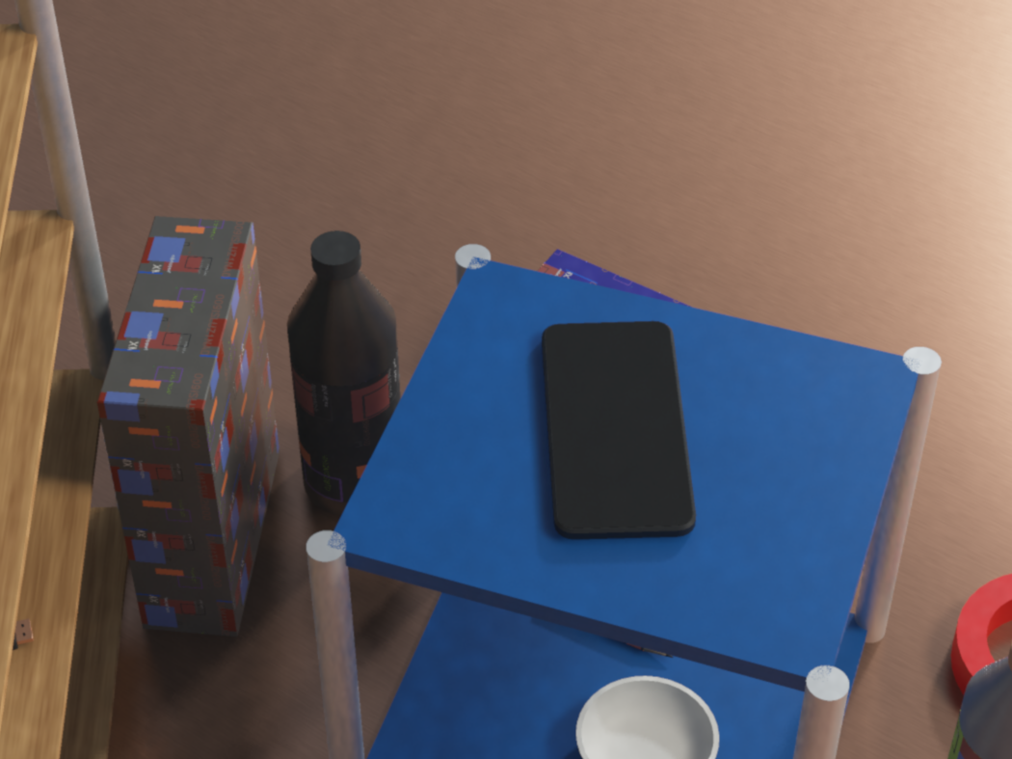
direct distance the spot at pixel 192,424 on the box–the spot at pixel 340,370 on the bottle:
136 mm
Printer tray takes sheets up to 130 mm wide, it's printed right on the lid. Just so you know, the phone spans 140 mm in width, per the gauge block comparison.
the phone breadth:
140 mm
